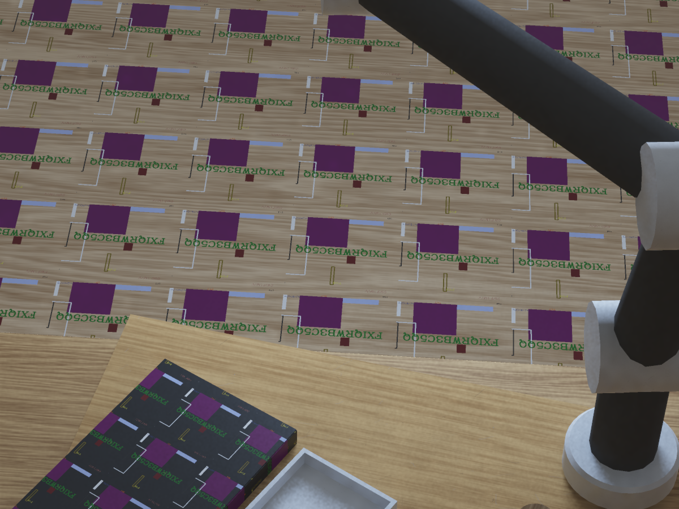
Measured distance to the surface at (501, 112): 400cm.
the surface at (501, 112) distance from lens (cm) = 400
